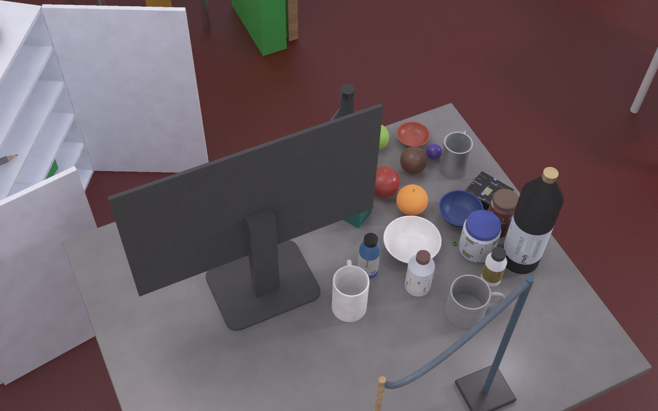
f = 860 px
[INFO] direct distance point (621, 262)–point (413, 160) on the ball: 1.01 meters
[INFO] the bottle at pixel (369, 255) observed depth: 1.83 meters
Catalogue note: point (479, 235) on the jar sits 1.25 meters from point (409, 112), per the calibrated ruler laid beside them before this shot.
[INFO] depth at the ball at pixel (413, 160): 2.03 meters
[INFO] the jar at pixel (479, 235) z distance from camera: 1.86 meters
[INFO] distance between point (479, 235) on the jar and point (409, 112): 1.25 meters
